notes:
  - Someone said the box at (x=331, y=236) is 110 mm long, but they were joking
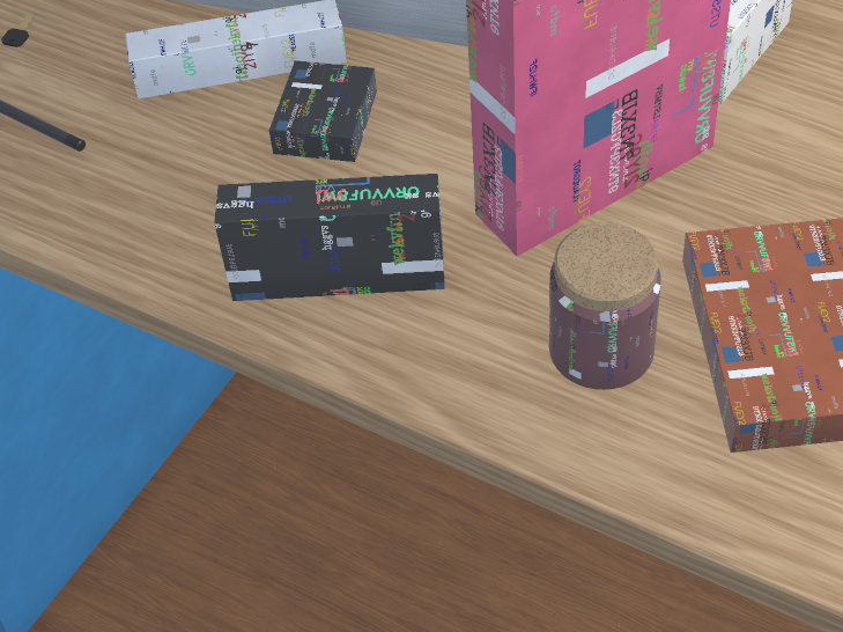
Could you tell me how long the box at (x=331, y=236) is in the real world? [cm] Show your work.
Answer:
Distance: about 109.1 cm
Edge pixels: (219, 243), (440, 230)
Apparent size = sqrt((440 - 219)^2 + (243 - 230)^2) = 221 px
Focal length: about 1490 px
Real size = distance * apparent size / focal length = 109.1 * 221 / 1490 = 16.2 cm
